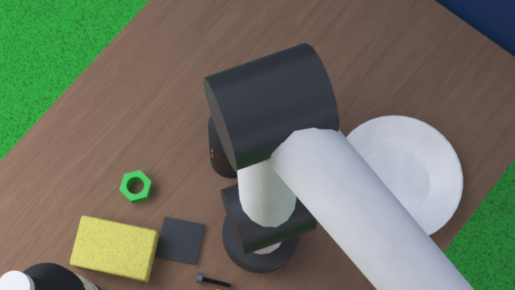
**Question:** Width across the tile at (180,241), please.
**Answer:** Approximately 5.6 cm.

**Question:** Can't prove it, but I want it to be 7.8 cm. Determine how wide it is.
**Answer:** Approximately 5.6 cm.

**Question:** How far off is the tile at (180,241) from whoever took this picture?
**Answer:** Approximately 94 cm.

